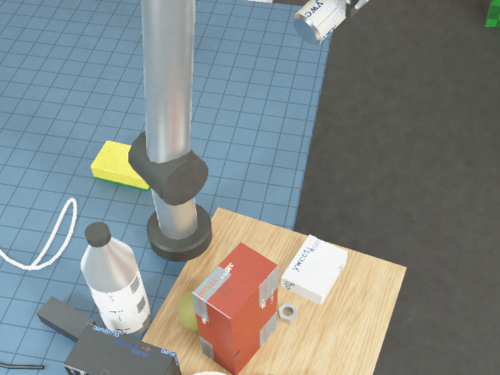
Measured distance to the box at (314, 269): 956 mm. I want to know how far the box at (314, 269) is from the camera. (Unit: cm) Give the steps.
Depth = 95.6 cm (given)
There's nothing to calculate: the depth is 95.6 cm.
